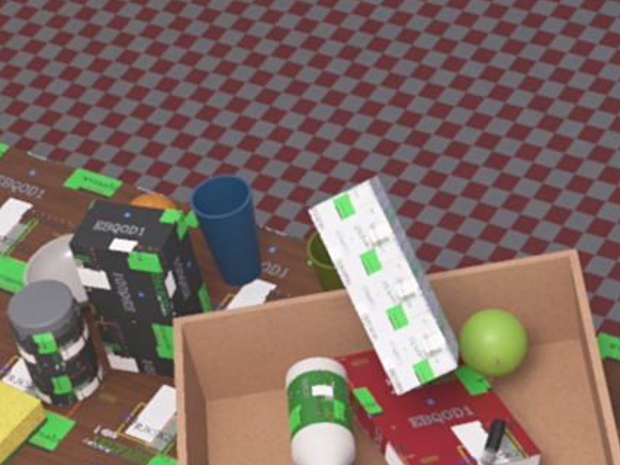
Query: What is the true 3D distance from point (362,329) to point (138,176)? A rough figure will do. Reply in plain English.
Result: Straight line: 5 feet.
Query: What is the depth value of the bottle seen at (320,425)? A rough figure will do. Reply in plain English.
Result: It's about 7 feet away.
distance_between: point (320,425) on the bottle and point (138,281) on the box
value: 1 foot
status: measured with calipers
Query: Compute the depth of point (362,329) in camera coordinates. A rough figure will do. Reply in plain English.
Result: The camera is 8 feet from point (362,329).
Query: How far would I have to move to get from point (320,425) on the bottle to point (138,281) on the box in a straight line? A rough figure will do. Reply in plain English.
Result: It comes to 1 foot.
